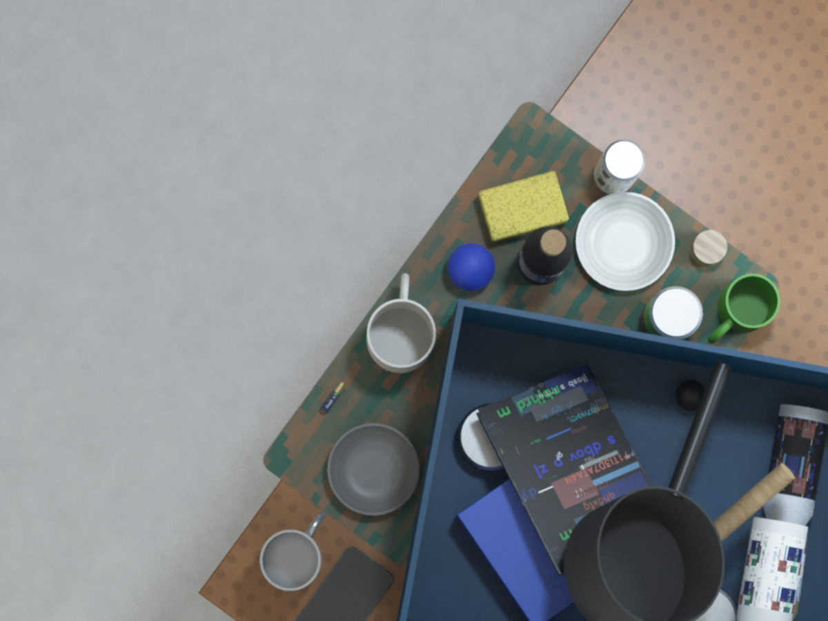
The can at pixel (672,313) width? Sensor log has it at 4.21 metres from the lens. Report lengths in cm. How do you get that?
Depth = 421.0 cm (from the question)
Edges: (644, 306), (701, 317)
Size in pixels = sqrt((701 - 644)^2 + (317 - 306)^2) = 58 px
Focal length ≈ 2690 px
Real size = depth * size in pixels / focal length = 421.0 * 58 / 2690 = 9.1 cm
